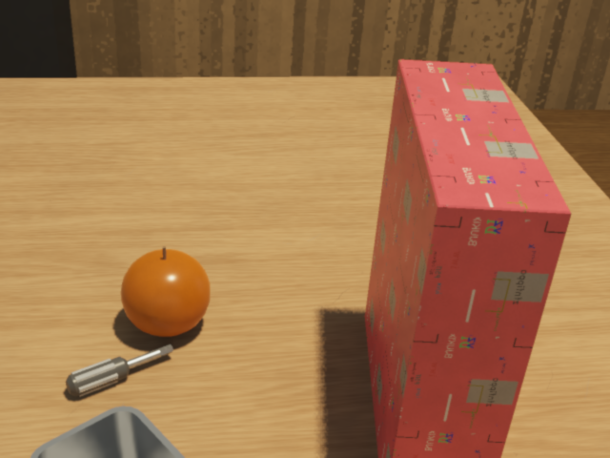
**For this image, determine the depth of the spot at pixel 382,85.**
40in

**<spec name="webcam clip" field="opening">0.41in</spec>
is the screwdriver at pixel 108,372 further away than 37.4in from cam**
no

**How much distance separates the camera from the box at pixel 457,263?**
14.6in

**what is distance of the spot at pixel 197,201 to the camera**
29.5in

